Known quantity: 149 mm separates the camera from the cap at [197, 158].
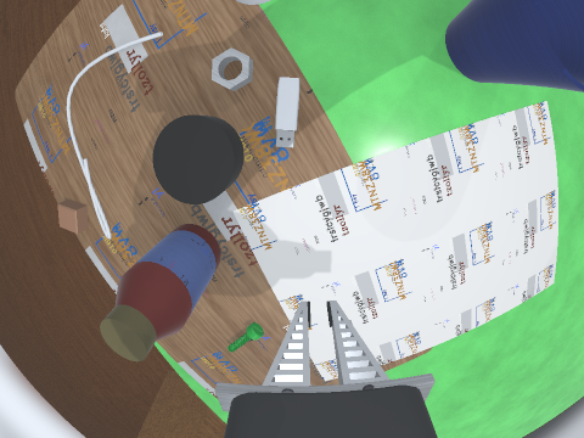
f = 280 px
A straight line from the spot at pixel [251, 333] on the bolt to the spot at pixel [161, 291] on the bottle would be 103 mm long.
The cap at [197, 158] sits 149 mm from the camera.
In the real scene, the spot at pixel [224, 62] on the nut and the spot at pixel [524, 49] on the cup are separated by 160 mm, point to point.
